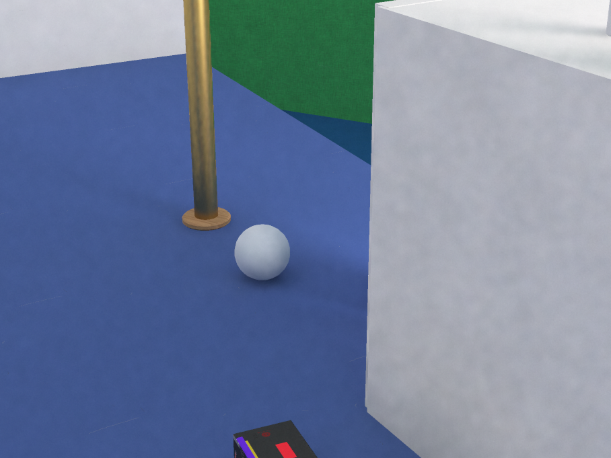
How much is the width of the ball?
5.5 centimeters
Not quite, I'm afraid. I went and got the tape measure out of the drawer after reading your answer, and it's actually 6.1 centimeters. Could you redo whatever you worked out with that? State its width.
6.1 centimeters
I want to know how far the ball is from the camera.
113.7 centimeters
